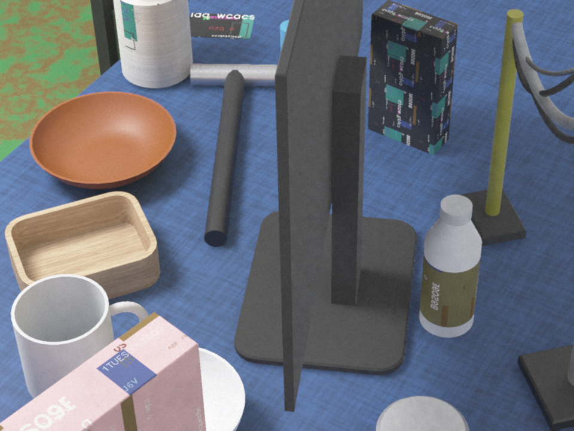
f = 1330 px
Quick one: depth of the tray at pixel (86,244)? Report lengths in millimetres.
1438
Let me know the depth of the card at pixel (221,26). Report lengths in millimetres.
1747
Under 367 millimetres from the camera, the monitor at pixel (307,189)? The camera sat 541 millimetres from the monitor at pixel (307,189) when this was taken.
no
